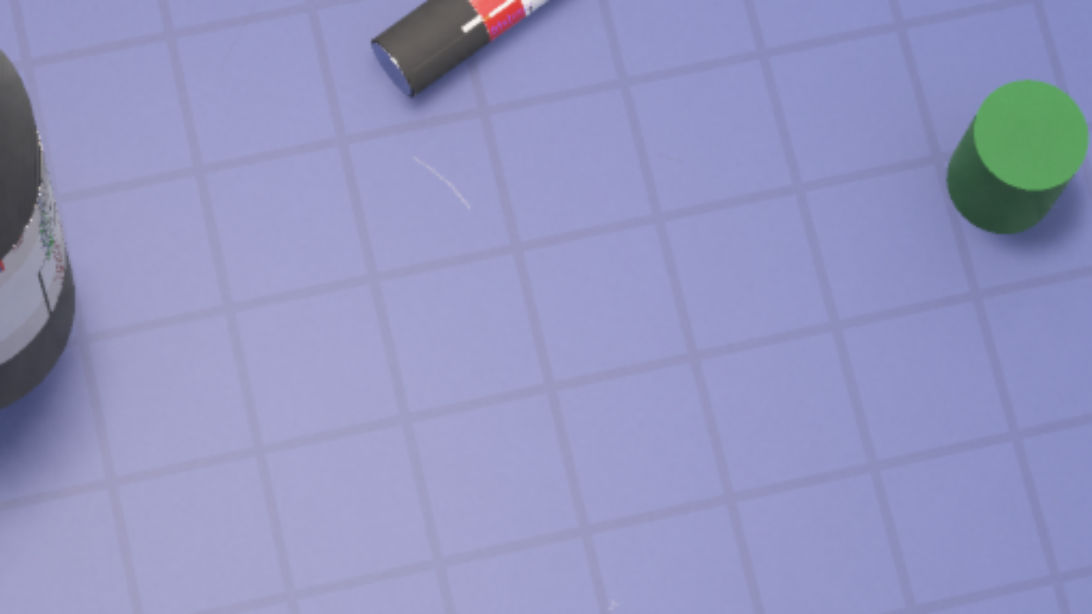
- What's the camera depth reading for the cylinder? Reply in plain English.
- The cylinder sits about 868 millimeters away.
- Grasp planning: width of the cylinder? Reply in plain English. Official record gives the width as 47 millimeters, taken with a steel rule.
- It's 47 millimeters, as stated.
